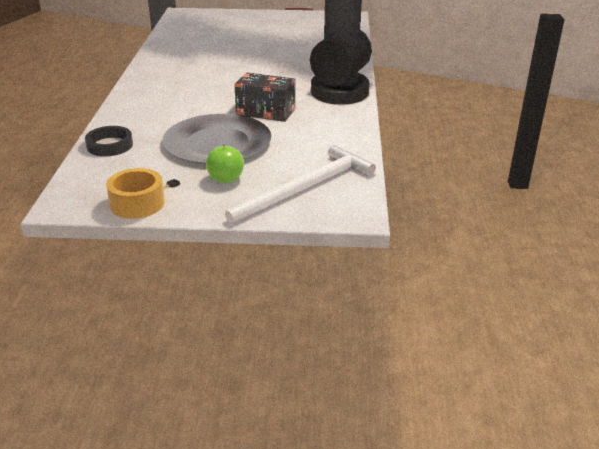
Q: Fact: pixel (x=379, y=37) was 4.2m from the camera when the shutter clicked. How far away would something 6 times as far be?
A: It works out to 25.2m.
